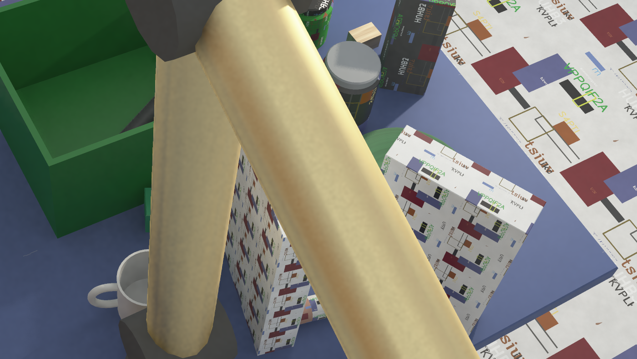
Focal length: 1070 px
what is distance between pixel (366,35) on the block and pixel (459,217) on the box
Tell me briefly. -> roughly 0.514 m
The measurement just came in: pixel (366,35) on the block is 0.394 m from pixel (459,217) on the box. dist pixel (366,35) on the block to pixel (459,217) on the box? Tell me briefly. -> From what you told me, 0.394 m.
